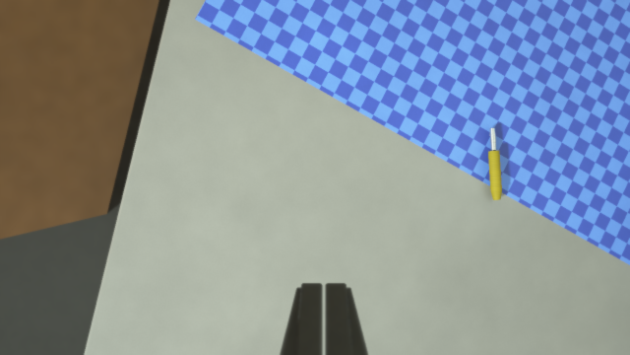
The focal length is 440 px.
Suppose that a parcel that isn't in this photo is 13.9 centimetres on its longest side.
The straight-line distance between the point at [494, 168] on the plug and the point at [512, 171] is 2.1 centimetres.
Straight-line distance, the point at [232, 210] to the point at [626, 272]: 32.3 centimetres.
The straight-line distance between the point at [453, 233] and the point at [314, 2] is 20.4 centimetres.
